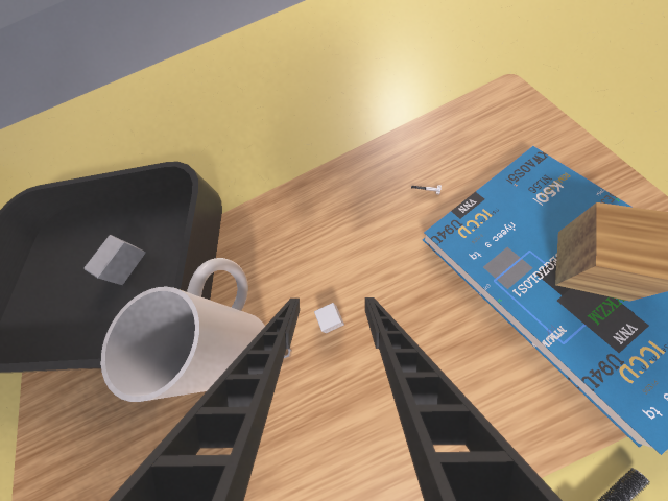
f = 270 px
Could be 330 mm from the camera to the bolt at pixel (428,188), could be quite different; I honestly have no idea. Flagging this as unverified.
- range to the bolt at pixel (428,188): 287 mm.
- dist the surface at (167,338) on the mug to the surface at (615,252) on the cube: 331 mm.
